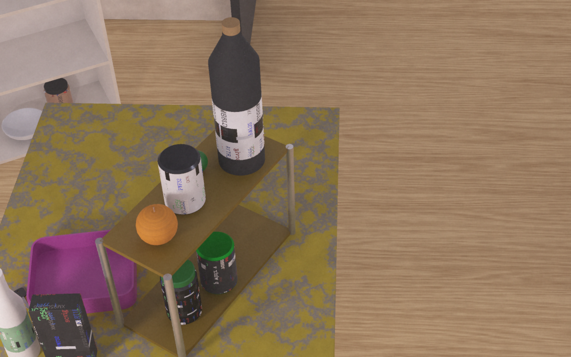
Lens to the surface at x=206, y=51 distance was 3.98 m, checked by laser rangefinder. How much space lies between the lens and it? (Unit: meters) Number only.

3.98

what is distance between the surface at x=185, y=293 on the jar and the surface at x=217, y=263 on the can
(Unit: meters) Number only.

0.1

